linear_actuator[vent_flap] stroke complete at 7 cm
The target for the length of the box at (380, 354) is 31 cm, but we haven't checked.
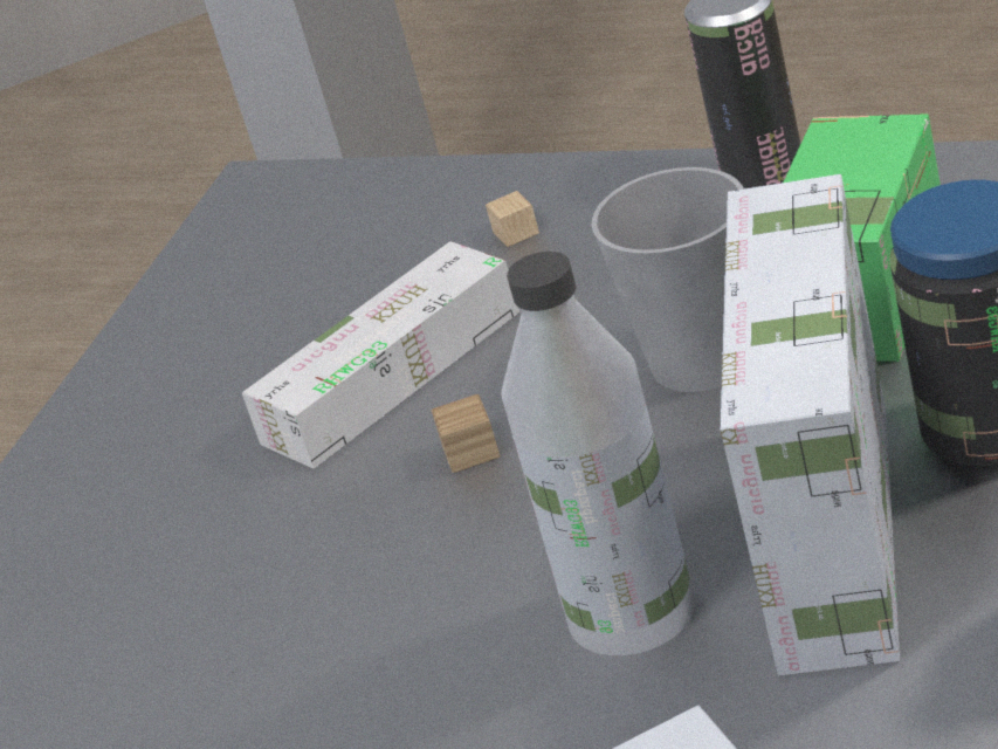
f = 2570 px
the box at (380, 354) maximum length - 18 cm
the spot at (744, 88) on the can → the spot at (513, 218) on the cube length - 17 cm
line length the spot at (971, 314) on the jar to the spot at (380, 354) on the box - 37 cm
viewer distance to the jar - 127 cm
